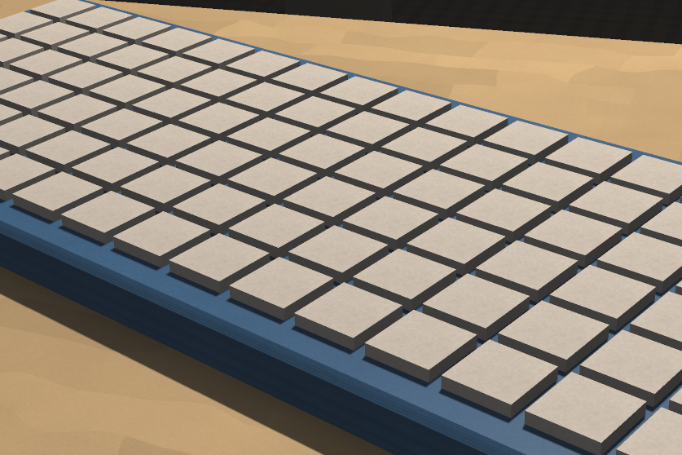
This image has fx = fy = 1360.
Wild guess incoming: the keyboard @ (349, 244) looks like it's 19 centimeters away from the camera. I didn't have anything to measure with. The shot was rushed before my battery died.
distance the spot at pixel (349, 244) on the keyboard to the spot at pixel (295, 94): 9.2 centimeters.
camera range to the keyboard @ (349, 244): 30.9 centimeters.
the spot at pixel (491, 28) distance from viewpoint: 227.3 centimeters.
